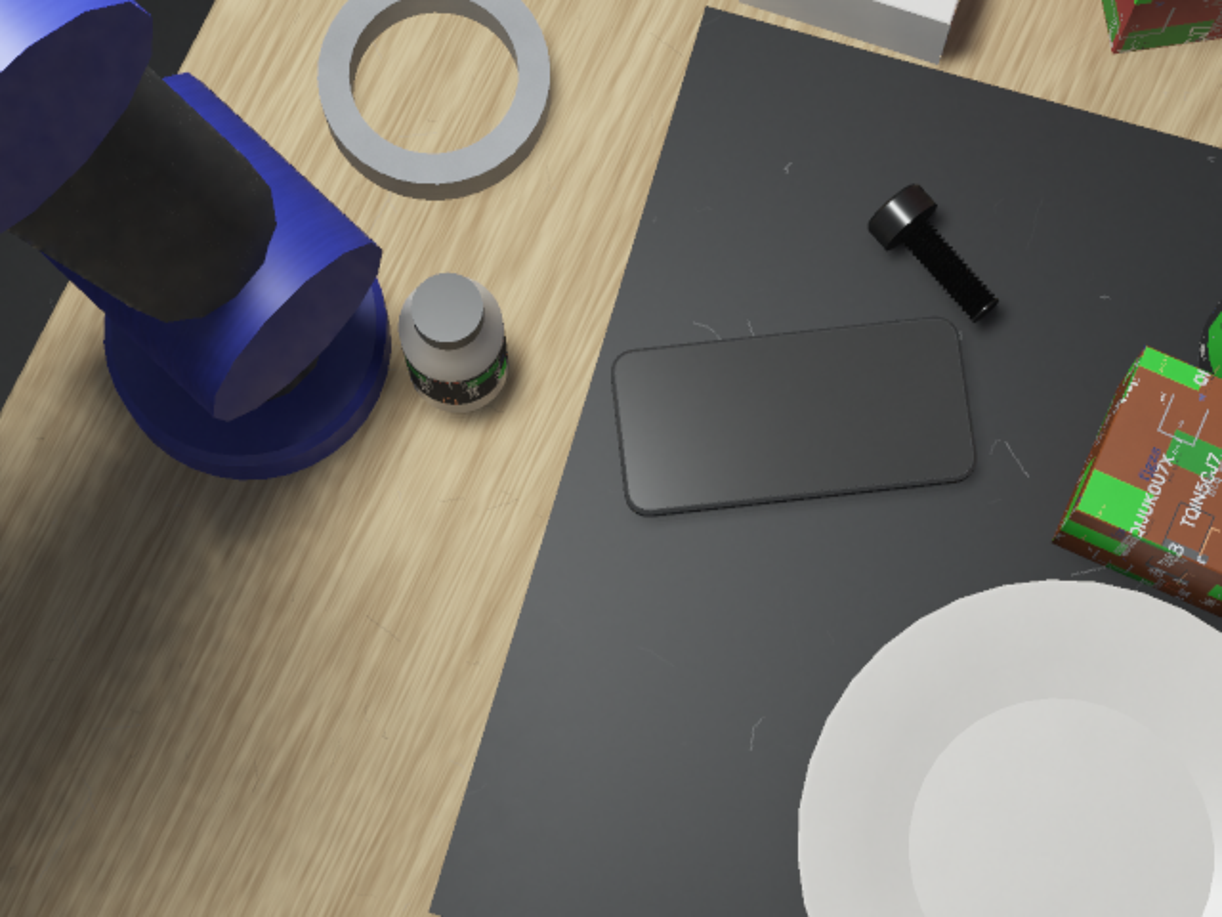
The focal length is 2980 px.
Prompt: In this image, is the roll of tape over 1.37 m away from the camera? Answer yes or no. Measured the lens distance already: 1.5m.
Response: yes

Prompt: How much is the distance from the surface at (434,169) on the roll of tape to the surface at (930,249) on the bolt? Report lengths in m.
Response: 0.25 m

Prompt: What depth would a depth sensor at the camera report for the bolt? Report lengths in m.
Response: 1.49 m

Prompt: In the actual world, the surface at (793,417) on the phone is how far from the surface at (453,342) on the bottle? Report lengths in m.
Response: 0.19 m

